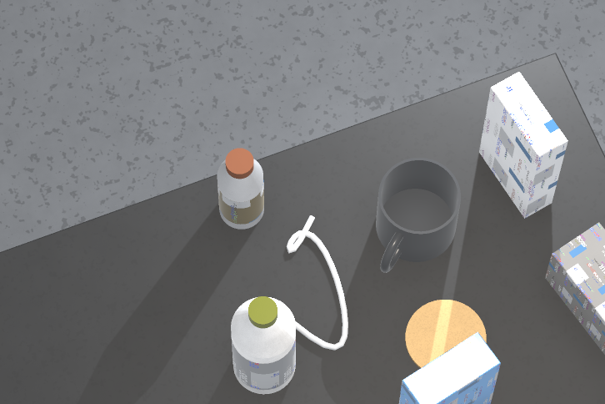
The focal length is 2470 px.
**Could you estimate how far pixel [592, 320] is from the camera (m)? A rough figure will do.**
It's 2.6 m away.

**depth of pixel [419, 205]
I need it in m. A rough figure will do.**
I'd estimate 2.7 m.

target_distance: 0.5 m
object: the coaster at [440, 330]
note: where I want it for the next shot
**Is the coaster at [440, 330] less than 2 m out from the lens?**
no

